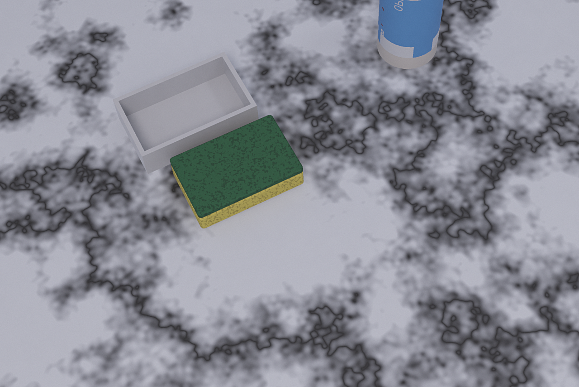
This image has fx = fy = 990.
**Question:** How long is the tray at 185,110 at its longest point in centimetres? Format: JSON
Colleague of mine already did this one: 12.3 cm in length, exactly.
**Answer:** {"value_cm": 12.3}

